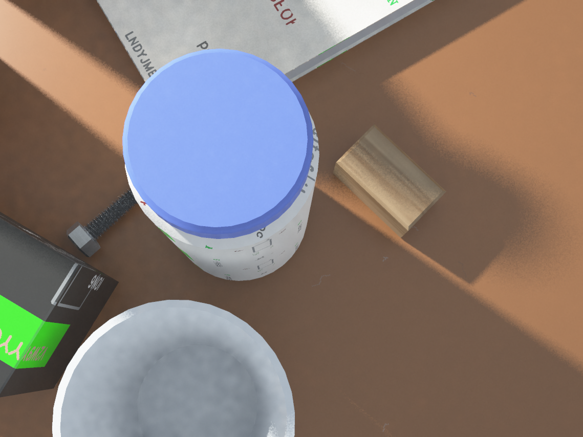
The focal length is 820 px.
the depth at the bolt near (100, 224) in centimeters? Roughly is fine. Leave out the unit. 40
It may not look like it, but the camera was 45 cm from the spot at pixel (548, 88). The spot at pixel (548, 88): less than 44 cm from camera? no
